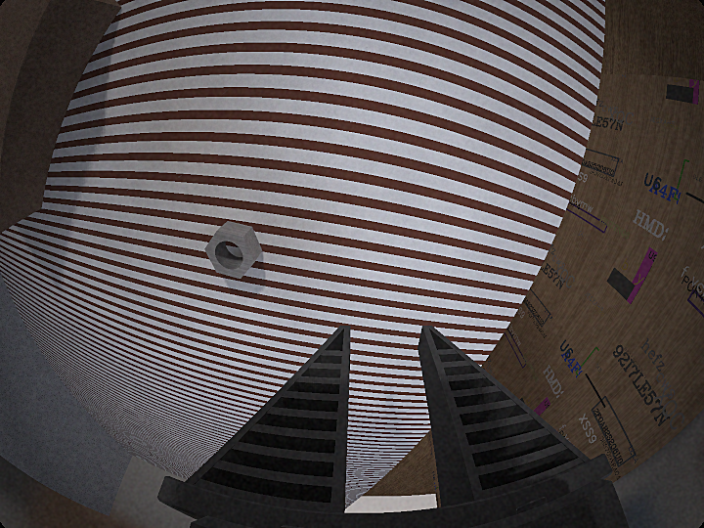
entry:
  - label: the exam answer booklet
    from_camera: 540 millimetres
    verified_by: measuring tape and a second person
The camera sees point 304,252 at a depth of 145 millimetres.
